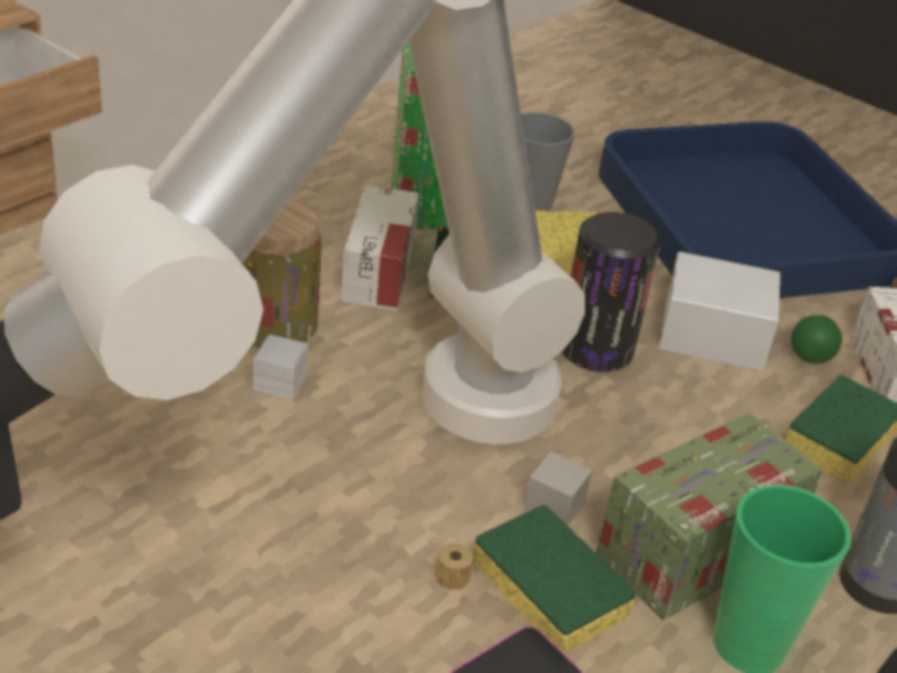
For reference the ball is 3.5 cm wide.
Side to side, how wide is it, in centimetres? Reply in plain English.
3.5 cm wide.
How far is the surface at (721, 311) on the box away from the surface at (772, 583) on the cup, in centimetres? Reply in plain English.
28.4 cm
